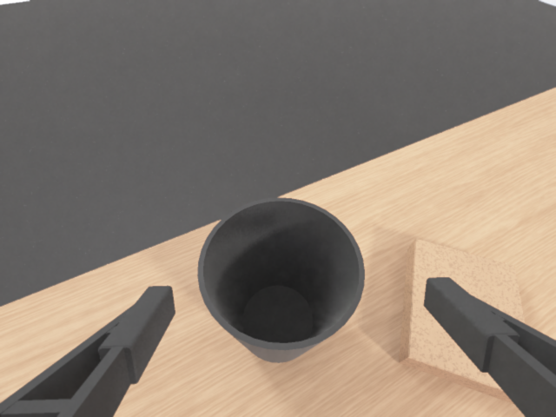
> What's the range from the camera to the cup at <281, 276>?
24.8 cm, roughly.
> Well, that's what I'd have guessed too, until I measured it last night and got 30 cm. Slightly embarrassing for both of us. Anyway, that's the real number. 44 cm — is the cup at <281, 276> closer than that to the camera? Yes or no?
Yes.
